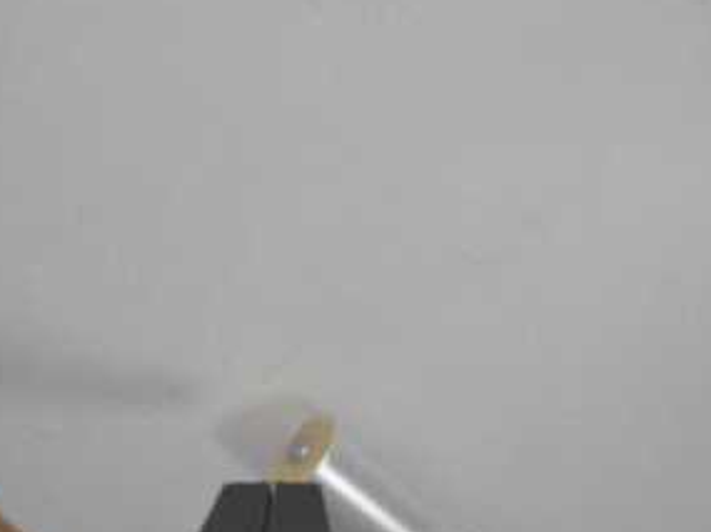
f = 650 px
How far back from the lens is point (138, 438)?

14 centimeters

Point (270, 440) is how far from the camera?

14.2 centimeters

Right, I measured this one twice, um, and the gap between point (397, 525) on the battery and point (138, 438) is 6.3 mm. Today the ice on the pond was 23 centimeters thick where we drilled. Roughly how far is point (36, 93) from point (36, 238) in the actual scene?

3 centimeters

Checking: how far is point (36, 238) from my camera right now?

12.1 centimeters

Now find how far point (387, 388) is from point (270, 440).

3 centimeters

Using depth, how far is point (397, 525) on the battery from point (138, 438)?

It looks closer to 6.3 centimeters, so I'd double-check that 6.3 mm.

